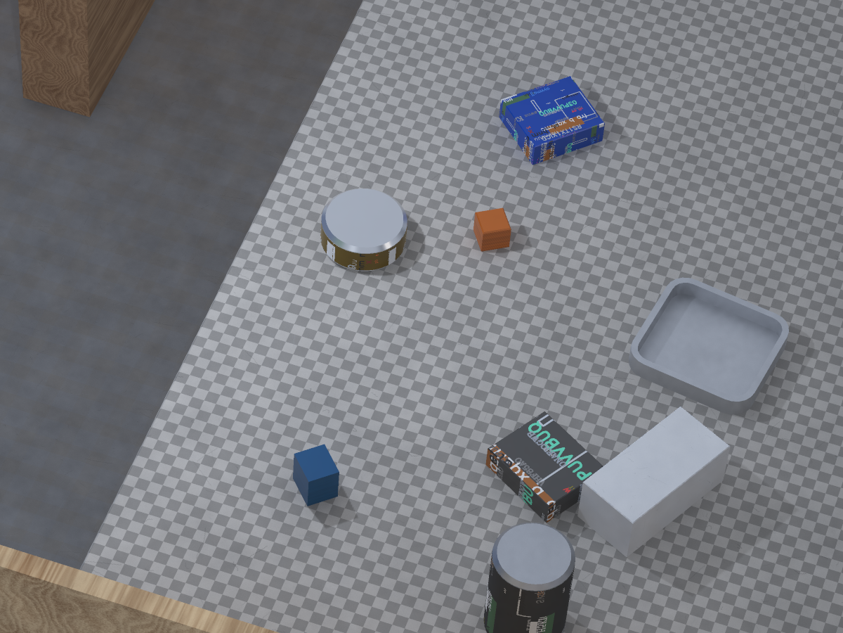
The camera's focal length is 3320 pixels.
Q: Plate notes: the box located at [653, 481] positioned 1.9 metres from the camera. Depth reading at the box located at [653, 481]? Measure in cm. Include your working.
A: Depth = 190.0 cm, as given
No estimate is needed, so the answer is 190.0 cm.
